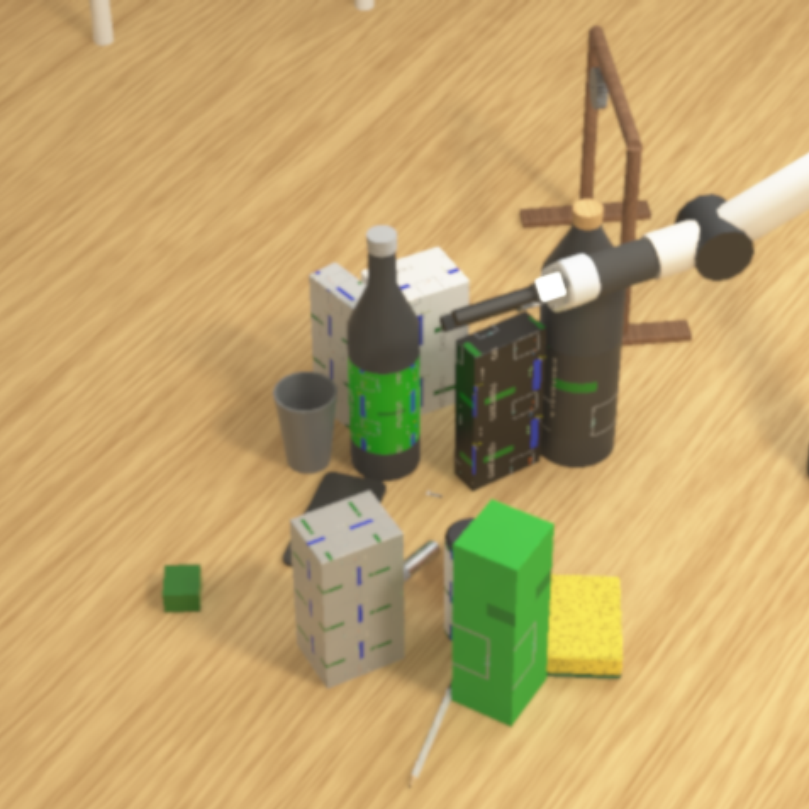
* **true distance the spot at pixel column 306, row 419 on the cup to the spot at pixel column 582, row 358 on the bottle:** 0.3 meters
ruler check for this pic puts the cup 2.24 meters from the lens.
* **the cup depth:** 2.24 meters
